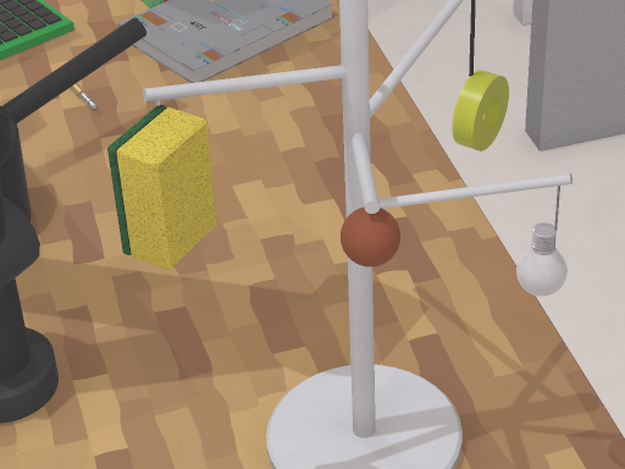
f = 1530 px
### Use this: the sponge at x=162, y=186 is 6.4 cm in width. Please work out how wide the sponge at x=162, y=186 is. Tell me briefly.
6.4 cm

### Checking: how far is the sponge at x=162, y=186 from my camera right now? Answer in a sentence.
It's 94.5 cm away.

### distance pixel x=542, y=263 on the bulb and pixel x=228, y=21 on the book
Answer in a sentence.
I get 76.5 cm.

